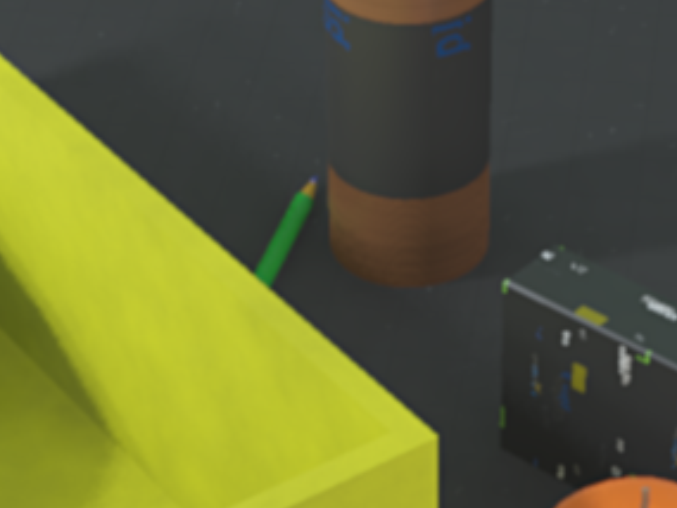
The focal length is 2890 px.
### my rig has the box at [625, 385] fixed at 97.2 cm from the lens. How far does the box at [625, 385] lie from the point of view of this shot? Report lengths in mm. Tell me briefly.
No need to estimate: it's 972 mm.

